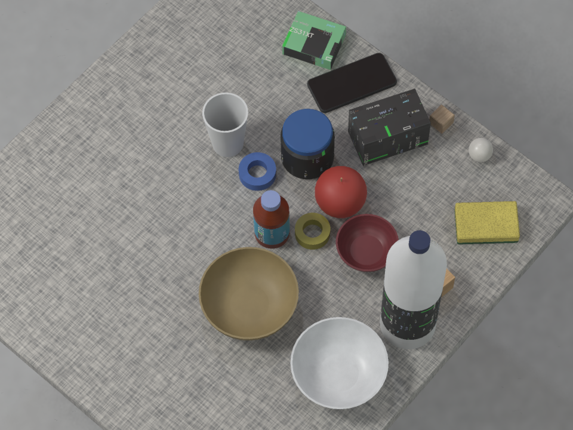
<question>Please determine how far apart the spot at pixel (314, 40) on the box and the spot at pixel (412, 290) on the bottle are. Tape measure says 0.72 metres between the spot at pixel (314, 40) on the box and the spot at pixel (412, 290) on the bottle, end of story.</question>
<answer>0.72 metres</answer>
